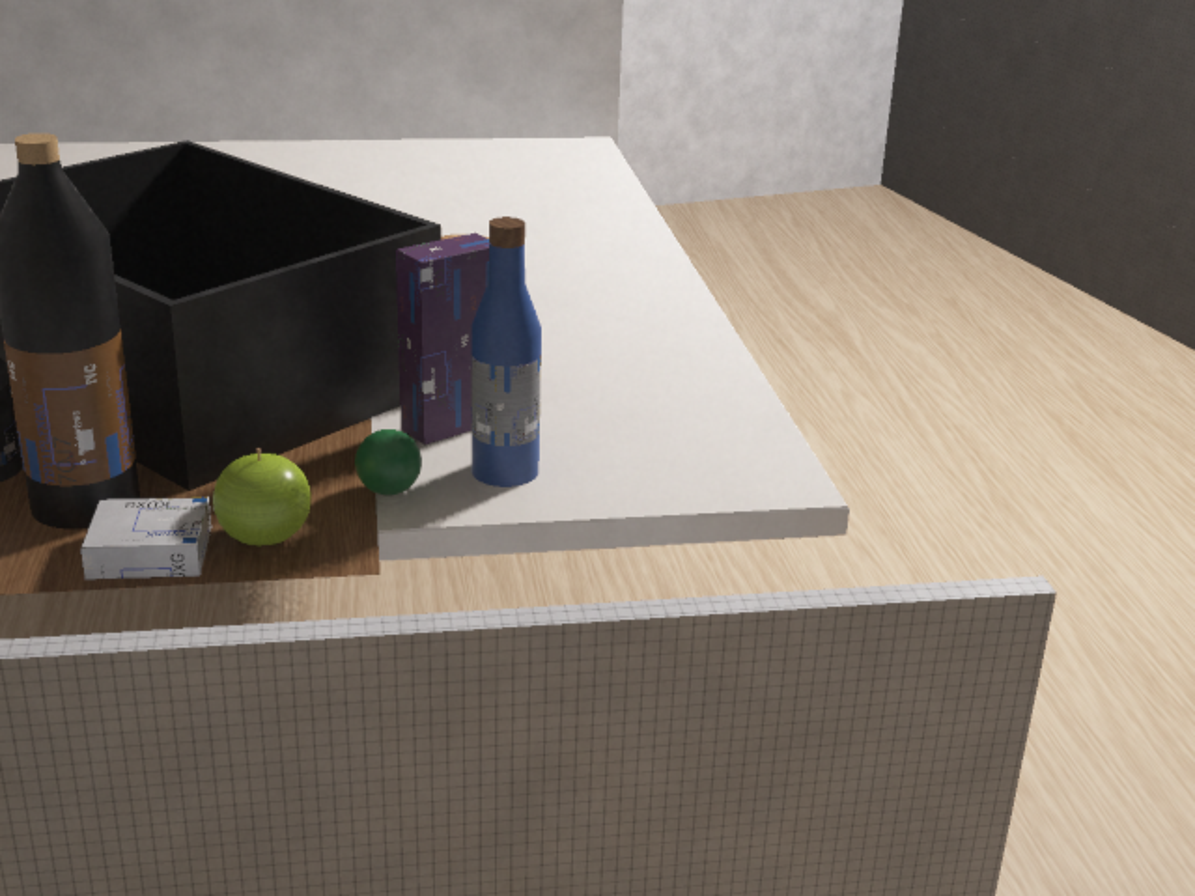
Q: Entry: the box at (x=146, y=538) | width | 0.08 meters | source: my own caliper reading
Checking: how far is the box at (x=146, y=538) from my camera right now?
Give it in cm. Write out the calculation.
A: True size = 8.0 cm (given)
Endpoints: (84, 538), (208, 538)
Size in pixels = 208 - 84 = 124 px
Focal length ≈ 1490 px
Depth = focal length × true size / size in pixels = 1490 × 8.0 / 124 = 96.1 cm
